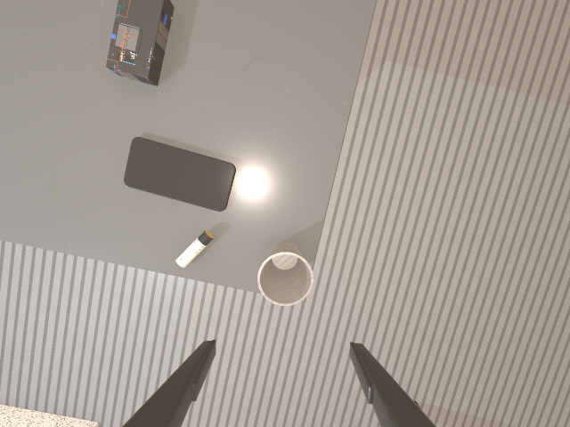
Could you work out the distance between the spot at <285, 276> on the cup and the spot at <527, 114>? That's roughly 66.4 inches.
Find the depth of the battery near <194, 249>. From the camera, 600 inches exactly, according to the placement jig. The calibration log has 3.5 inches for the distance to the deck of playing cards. About 14.6 inches, going by the photo. Is 600 inches a typo?
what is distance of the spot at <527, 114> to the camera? I'd say 50.6 inches.
